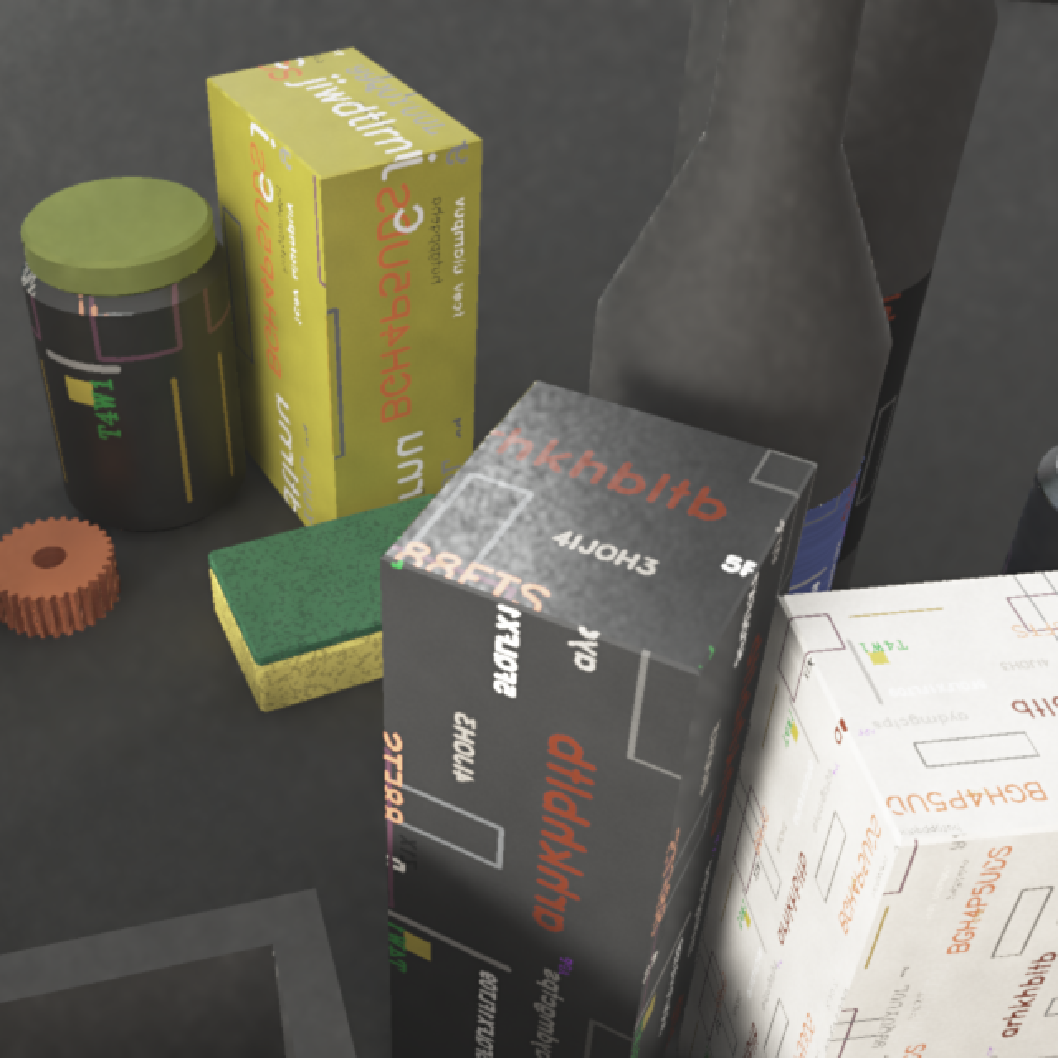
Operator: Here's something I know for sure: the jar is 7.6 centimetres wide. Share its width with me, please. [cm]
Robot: 7.6
